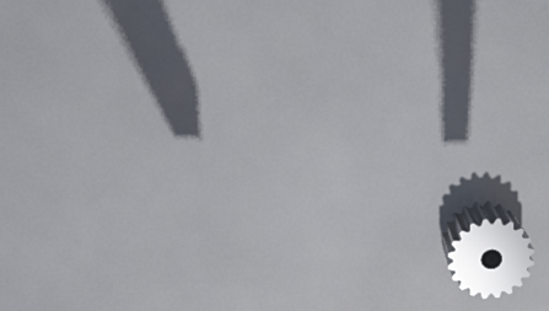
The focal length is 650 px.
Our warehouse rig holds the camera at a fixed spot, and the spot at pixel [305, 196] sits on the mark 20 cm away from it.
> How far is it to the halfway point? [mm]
100
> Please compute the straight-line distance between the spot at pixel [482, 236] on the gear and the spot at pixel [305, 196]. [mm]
55
